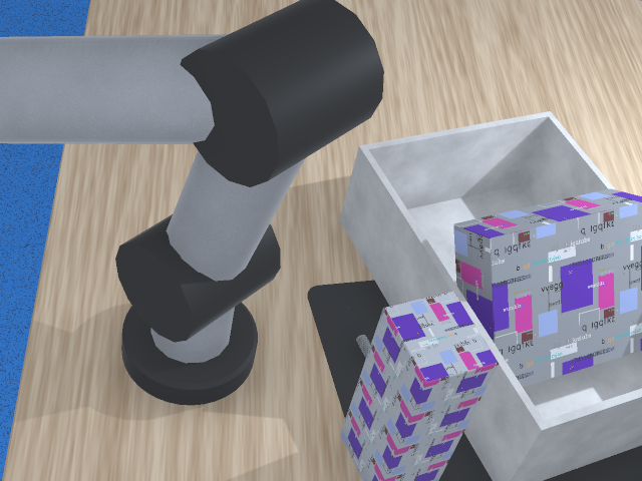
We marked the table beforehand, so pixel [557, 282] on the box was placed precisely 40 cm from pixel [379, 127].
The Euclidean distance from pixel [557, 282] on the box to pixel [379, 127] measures 40 cm.
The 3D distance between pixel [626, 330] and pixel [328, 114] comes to 51.7 cm.
